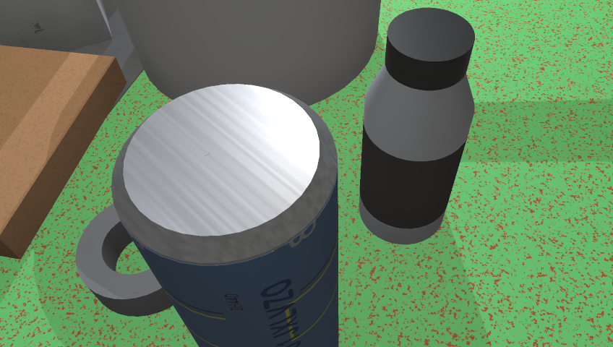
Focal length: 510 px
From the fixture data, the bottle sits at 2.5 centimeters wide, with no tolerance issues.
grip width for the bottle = 2.5 centimeters.
